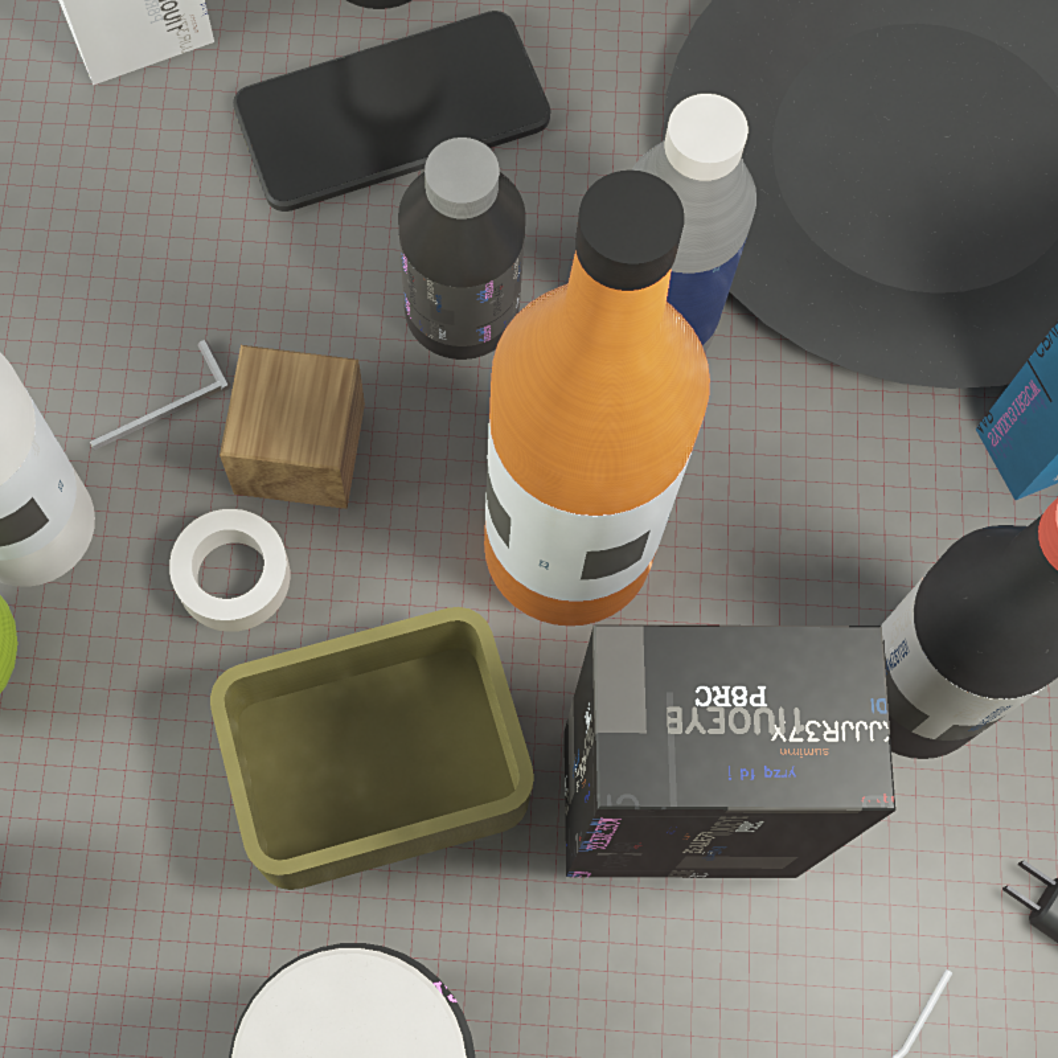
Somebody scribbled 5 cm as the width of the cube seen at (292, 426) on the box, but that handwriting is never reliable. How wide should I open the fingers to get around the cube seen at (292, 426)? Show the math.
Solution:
Depth ≈ 74.2 cm
Endpoints: (227, 417), (358, 434)
Span in pixels = sqrt((358 - 227)^2 + (434 - 417)^2) = 132 px
Focal length ≈ 1720 px
Physical span = depth * span in pixels / focal length = 74.2 * 132 / 1720 = 5.7 cm
